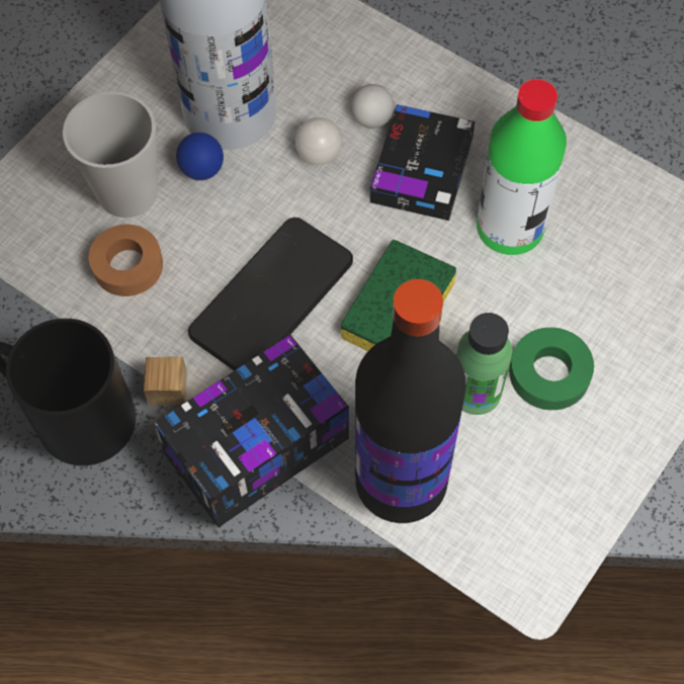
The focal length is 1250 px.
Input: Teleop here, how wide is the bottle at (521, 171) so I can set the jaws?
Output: 6 cm
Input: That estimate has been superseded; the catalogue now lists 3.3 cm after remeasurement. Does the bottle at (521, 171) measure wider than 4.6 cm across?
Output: no
